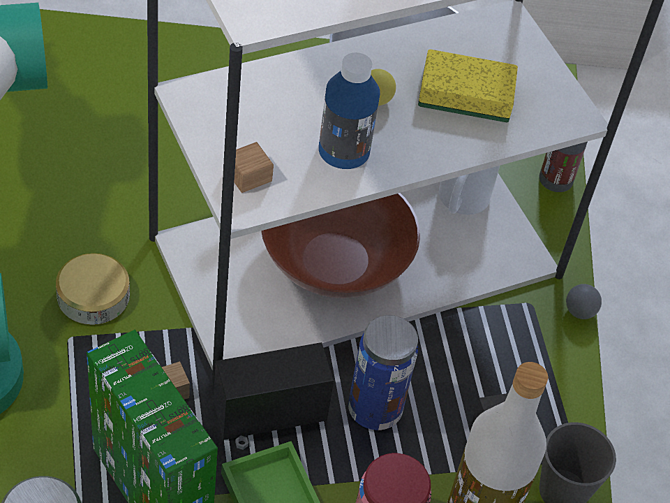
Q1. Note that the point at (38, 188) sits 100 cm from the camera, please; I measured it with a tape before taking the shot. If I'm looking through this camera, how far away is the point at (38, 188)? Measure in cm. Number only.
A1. 100

